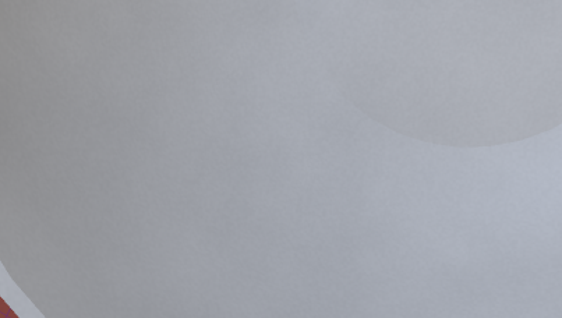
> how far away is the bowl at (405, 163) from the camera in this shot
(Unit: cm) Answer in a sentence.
The depth of the bowl at (405, 163) is 16 centimeters.
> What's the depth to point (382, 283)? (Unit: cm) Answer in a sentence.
The depth at point (382, 283) is 15 centimeters.
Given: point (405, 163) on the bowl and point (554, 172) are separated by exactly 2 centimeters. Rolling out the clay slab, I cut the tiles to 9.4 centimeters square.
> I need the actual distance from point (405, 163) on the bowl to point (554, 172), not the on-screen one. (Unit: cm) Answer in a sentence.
Taking depth into account, point (405, 163) on the bowl and point (554, 172) are 2 centimeters apart.
